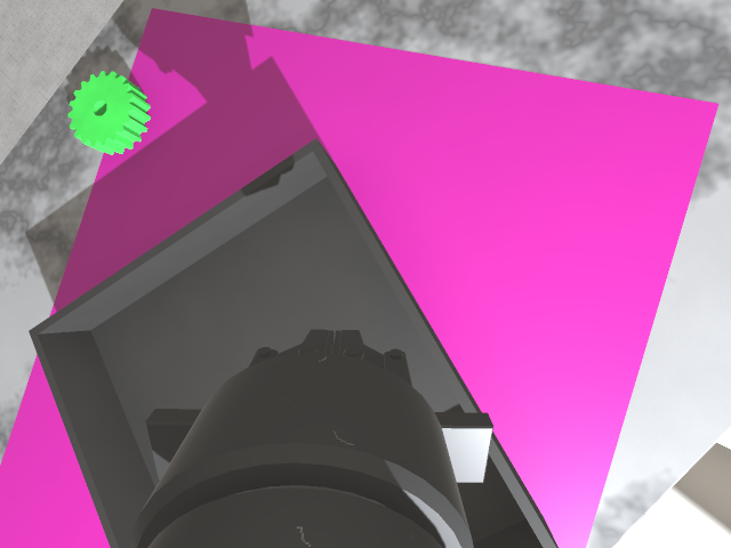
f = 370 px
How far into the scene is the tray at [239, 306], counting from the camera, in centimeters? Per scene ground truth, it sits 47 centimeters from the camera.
47 cm.

